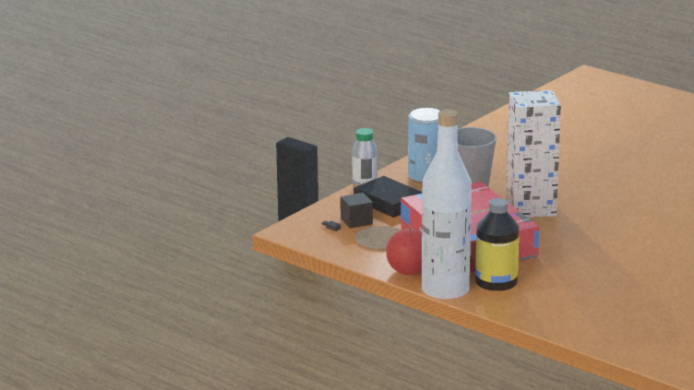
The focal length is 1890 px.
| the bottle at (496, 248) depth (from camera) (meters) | 2.97 |
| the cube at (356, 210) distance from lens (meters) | 3.2 |
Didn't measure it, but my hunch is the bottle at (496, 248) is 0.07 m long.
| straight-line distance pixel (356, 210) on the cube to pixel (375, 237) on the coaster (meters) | 0.06 |
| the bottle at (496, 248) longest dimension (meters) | 0.15 |
